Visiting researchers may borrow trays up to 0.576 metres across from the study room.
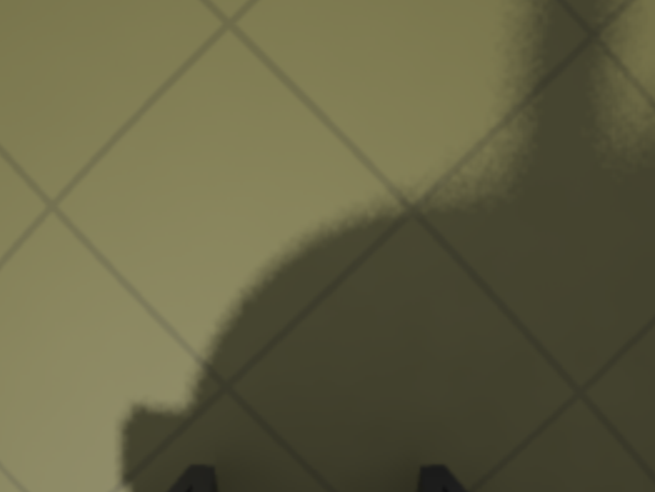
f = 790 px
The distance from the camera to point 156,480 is 0.141 metres.
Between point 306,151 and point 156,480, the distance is 0.067 metres.
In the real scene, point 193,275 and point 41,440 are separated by 0.044 metres, point to point.
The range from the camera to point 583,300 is 0.136 metres.
